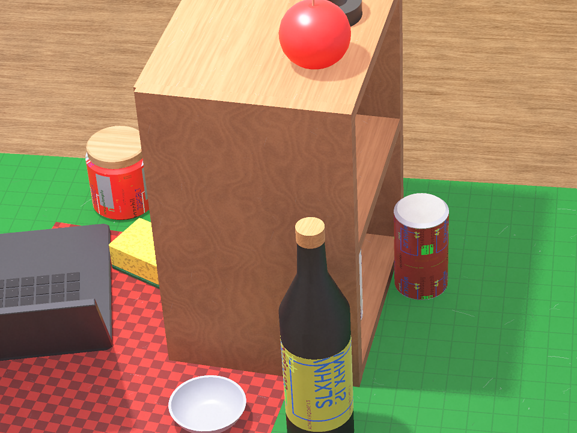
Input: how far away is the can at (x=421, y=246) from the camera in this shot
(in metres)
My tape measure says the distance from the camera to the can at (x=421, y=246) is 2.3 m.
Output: 2.3 m
